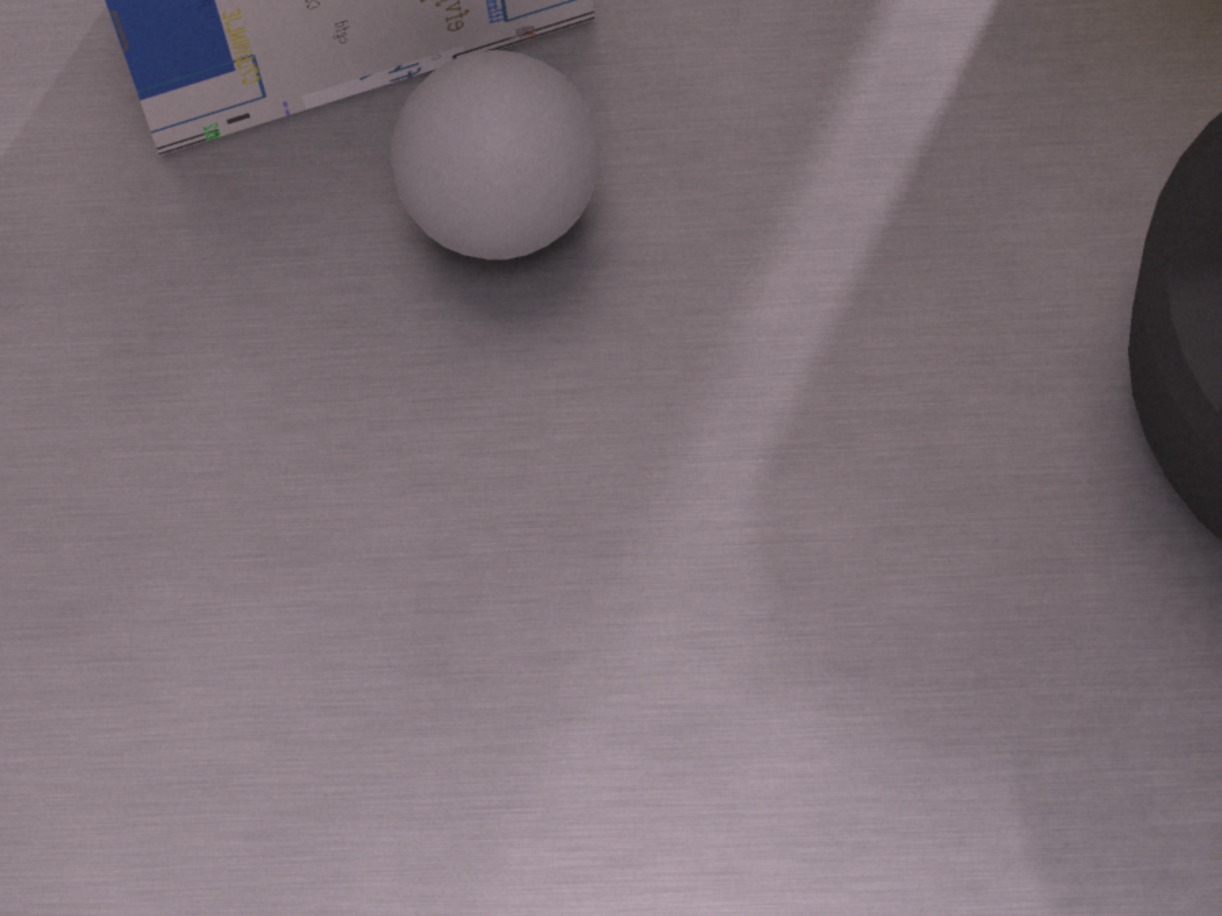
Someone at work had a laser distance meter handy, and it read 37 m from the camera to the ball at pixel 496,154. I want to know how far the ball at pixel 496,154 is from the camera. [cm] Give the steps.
37 m can't be right, so I'll go by the picture.
True size ≈ 3.9 cm
Endpoints: (422, 82), (569, 228)
Size in pixels = √((569 - 422)² + (228 - 82)²) = 207 px
Focal length ≈ 3250 px
Distance = focal length · true size / size in pixels = 3250 · 3.9 / 207 = 61.2 cm
